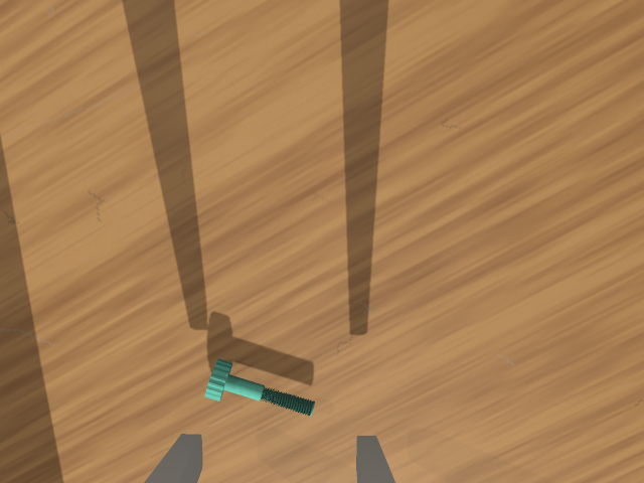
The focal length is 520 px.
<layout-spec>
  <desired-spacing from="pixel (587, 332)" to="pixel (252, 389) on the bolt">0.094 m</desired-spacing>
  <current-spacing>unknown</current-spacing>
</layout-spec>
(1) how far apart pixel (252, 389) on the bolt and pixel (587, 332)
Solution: About 0.084 m
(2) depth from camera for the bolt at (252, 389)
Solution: About 0.128 m
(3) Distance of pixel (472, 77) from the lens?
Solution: About 0.118 m
